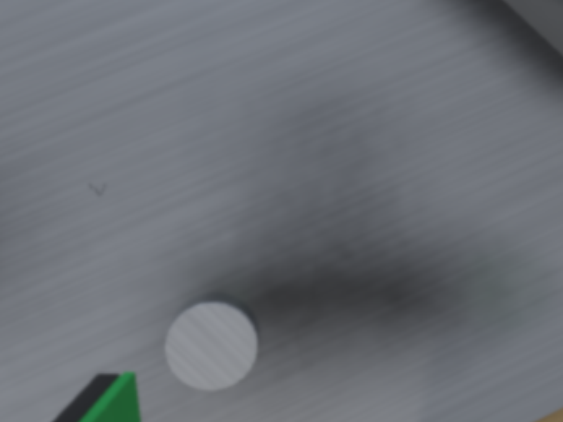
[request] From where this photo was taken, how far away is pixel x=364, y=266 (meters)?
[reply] 0.163
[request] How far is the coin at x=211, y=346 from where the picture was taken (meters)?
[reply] 0.165
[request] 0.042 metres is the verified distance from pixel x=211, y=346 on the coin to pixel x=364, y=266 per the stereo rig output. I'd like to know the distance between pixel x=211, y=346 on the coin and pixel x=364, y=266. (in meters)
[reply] 0.042
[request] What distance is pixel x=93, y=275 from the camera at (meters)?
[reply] 0.169
